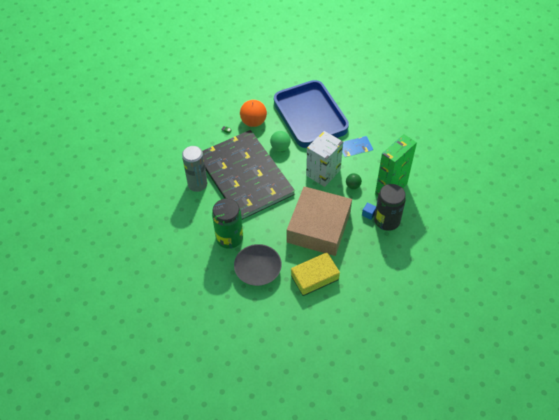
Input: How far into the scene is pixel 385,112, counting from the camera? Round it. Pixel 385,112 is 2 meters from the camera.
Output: 2 meters
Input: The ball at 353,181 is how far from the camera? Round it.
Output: 1.8 meters
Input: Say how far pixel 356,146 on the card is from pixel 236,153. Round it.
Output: 0.3 meters
